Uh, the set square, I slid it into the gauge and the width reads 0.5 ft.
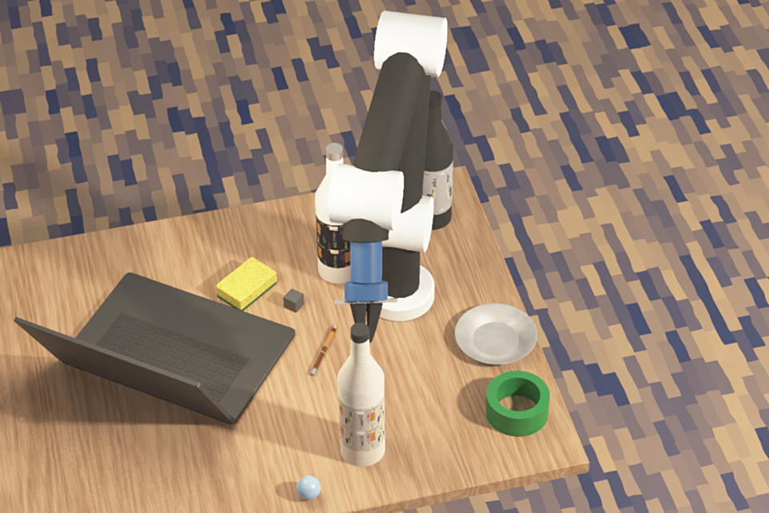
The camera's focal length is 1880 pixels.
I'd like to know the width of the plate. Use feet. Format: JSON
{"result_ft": 0.5}
